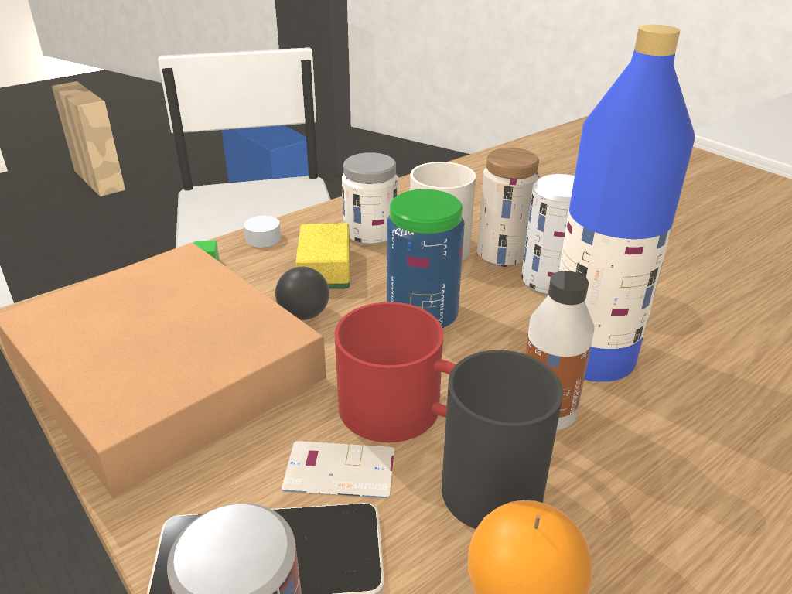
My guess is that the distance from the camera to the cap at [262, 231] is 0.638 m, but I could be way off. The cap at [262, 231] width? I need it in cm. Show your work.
Distance: about 85.9 cm
Opposite edges: (244, 231), (280, 231)
Size in pixels = 280 - 244 = 36 px
Focal length: about 690 px
Physical size = distance * size in pixels / focal length = 85.9 * 36 / 690 = 4.5 cm
